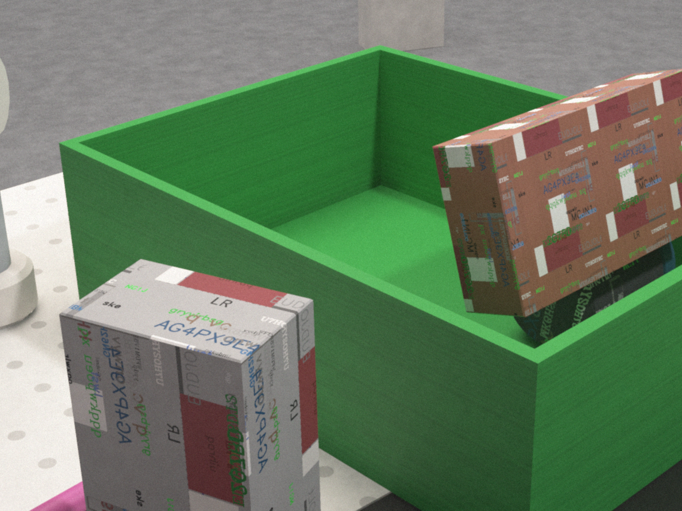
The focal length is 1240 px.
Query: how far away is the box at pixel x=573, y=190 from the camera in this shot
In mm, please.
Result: 691
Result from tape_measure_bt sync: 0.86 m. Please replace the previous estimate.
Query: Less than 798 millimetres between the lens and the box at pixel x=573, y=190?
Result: No.
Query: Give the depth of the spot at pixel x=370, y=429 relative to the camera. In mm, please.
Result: 829
